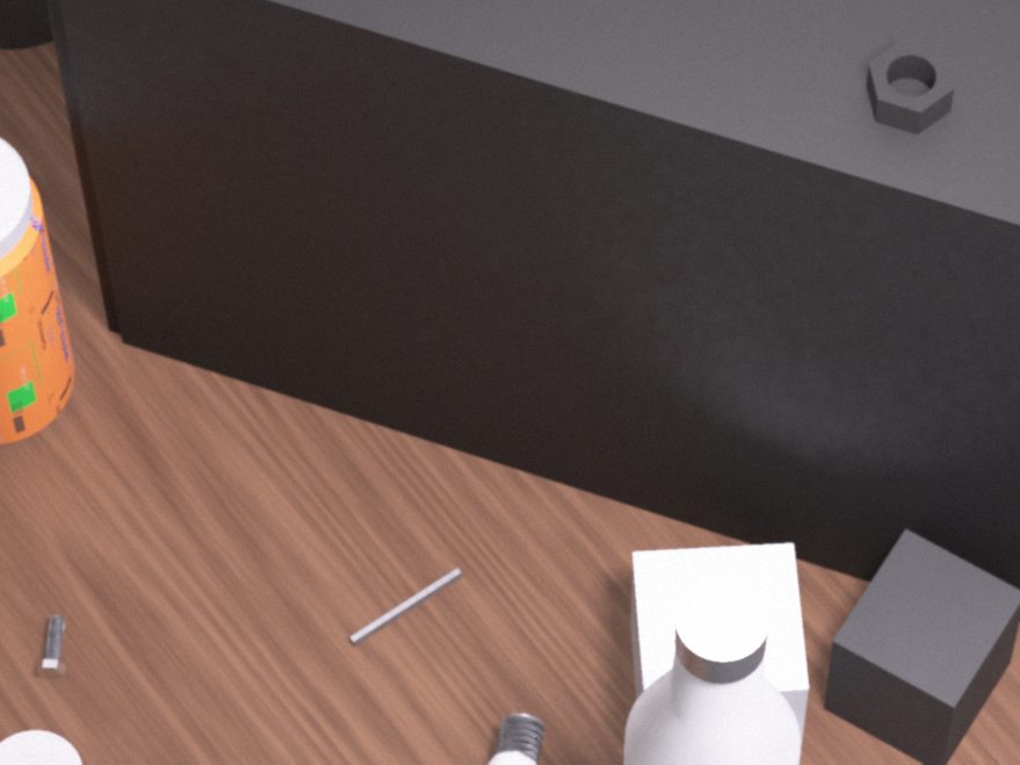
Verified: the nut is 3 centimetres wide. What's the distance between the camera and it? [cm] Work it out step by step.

Actual span ~ 3.0 cm, as given
Edges: (867, 74), (952, 99)
Span in pixels = sqrt((952 - 867)**2 + (99 - 74)**2) = 89 px
Focal length ~ 3960 px
Depth = focal length * actual span / span in pixels = 3960 * 3.0 / 89 = 133.5 cm
